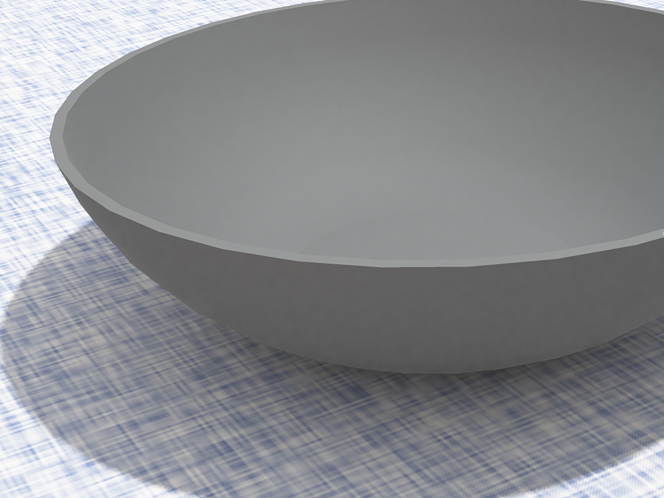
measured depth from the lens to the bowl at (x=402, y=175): 15.6 inches
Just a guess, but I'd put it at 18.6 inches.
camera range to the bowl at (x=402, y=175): 15.6 inches
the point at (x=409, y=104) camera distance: 15.9 inches
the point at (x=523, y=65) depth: 15.8 inches
